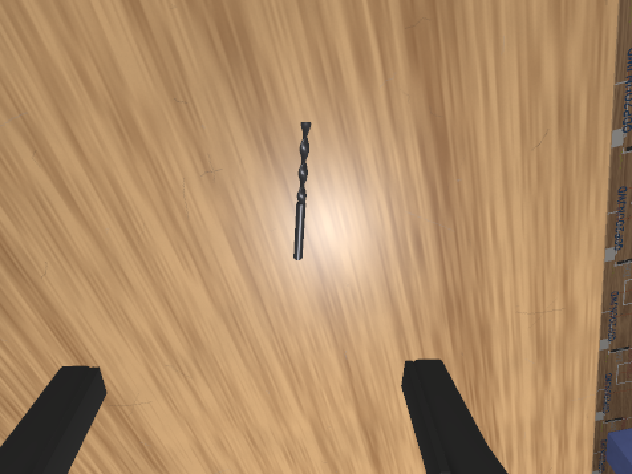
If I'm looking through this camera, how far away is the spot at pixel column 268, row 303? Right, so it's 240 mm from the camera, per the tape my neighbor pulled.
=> 240 mm
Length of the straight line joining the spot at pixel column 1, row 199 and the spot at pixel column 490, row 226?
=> ~244 mm
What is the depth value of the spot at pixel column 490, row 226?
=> ~223 mm
